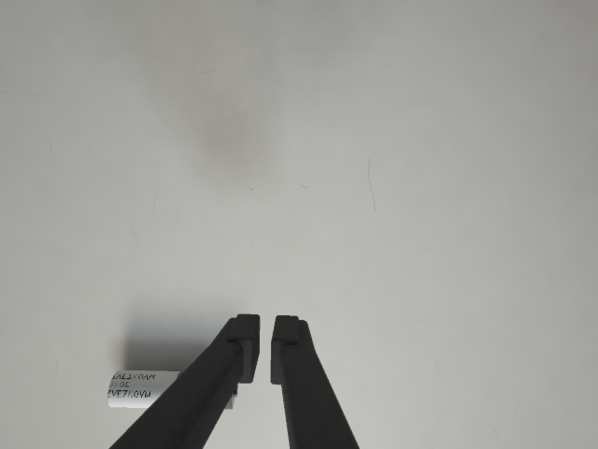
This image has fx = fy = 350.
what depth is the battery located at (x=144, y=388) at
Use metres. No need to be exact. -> 0.14 meters
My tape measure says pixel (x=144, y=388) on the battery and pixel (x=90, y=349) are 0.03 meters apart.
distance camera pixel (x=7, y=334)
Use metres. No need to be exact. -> 0.14 meters
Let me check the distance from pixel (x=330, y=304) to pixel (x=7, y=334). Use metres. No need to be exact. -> 0.13 meters
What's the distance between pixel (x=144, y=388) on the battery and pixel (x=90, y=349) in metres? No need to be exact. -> 0.03 meters
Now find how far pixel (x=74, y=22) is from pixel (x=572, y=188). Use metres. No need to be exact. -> 0.2 meters
